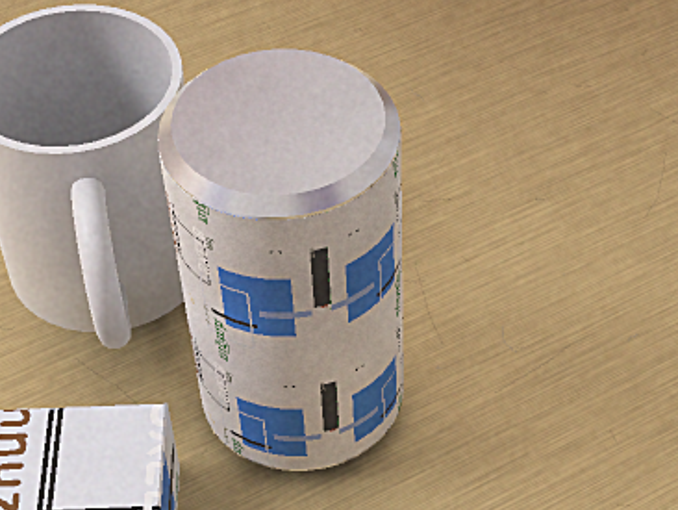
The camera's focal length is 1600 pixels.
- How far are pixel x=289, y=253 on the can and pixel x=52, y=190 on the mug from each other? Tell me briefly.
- About 11 centimeters, straight-line.
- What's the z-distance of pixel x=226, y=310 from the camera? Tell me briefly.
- The depth is 45 centimeters.
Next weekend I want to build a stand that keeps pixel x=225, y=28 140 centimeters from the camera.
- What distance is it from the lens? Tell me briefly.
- Approximately 66 centimeters.
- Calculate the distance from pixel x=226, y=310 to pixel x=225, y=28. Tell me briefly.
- Just about 23 centimeters.
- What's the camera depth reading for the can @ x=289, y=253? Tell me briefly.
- 43 centimeters from the camera.
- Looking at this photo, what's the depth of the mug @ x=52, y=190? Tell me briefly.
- Estimated at 50 centimeters.
